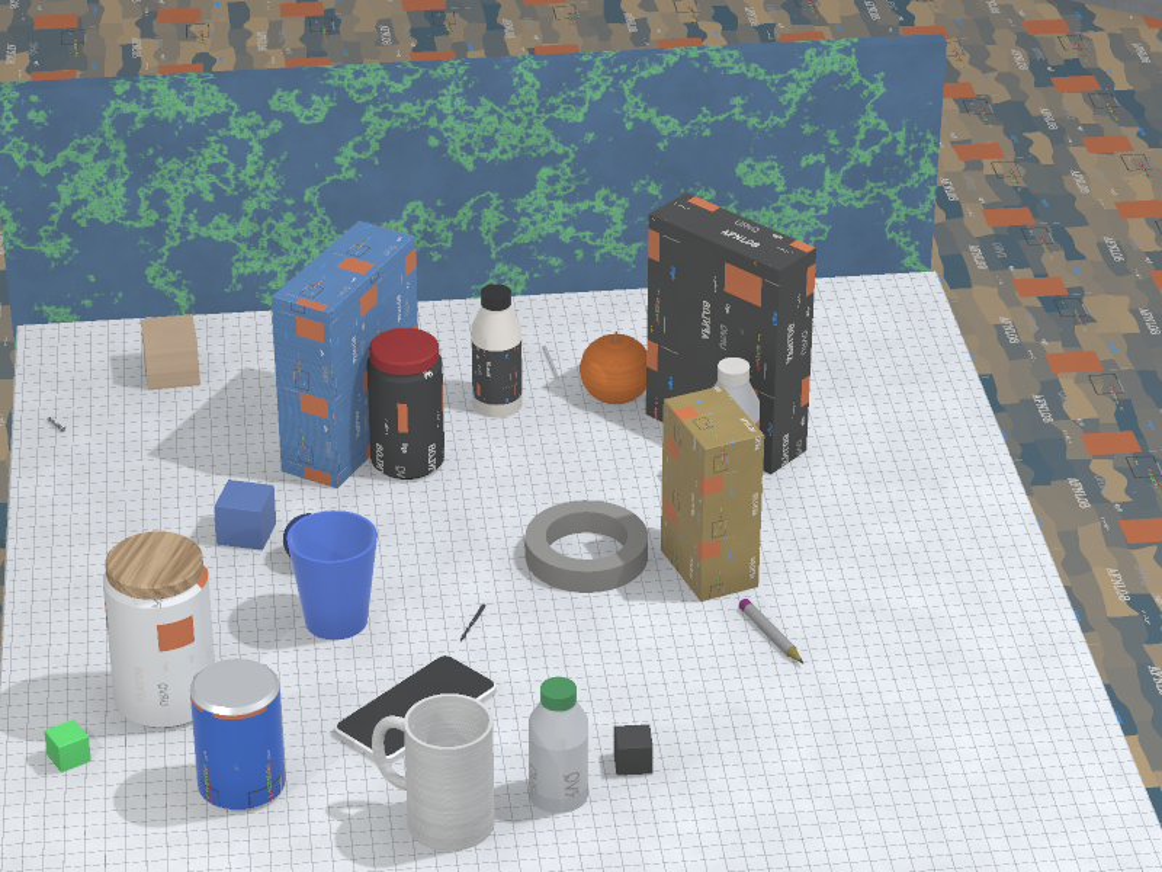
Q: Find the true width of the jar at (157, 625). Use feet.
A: 0.3 ft
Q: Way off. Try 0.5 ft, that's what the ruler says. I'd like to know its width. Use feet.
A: 0.5 ft
